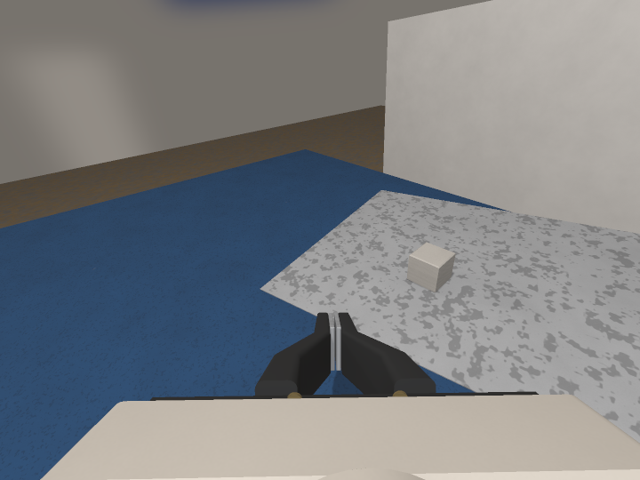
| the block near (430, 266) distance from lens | 26.7 cm |
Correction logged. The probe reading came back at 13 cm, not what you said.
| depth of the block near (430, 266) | 13 cm |
